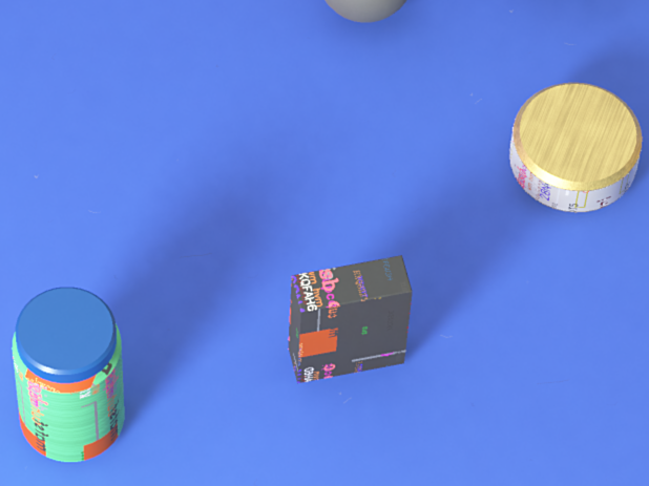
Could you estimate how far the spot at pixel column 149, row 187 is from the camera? 2.1 m
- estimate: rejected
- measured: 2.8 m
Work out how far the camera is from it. 2.8 m
